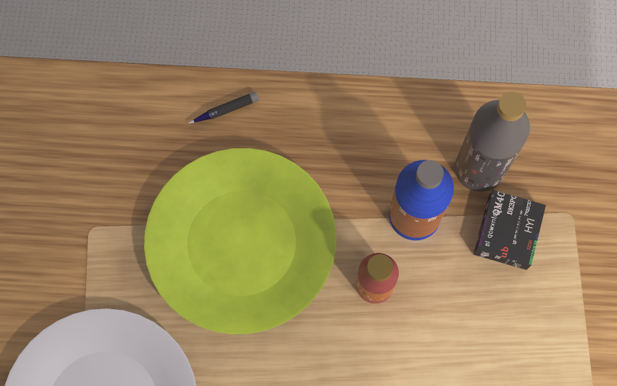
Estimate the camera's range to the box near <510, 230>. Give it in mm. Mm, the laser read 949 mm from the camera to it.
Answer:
From what you told me, 949 mm.
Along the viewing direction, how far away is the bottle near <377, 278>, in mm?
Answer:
Depth: 872 mm.
